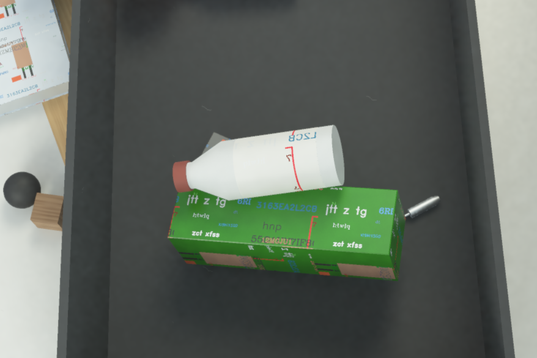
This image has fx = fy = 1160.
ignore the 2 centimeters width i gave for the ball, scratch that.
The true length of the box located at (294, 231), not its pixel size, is 22.8 centimeters.
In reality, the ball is 3.6 centimeters wide.
